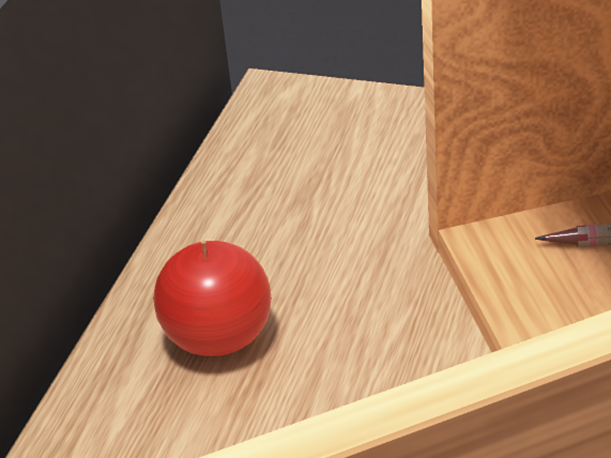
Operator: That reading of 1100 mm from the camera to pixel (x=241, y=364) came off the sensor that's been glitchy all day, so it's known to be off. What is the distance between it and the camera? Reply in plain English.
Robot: Close to 786 mm.
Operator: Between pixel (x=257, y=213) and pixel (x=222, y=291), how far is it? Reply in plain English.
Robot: ~142 mm
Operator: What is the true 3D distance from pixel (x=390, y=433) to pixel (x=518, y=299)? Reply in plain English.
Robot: Close to 486 mm.
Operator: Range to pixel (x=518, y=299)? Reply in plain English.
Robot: Maybe 784 mm.
